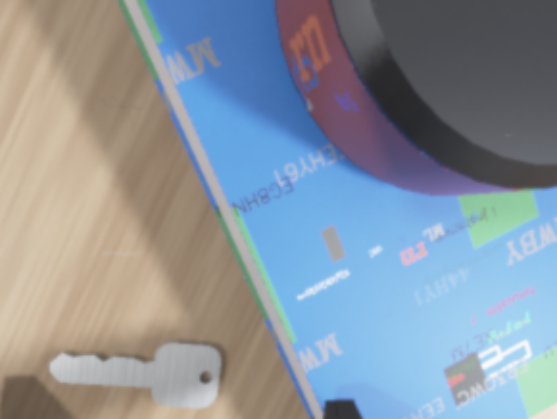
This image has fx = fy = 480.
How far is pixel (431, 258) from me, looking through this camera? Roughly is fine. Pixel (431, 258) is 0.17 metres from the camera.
Using the given value, 0.17 metres.
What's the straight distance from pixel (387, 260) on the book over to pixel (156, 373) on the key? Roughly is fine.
It comes to 0.1 metres.
